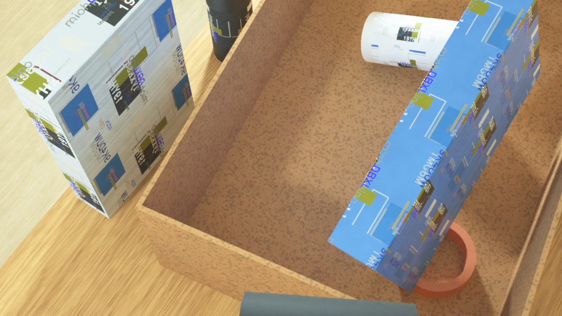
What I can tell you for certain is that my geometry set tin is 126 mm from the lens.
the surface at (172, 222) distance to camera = 786 mm
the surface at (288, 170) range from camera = 1000 mm
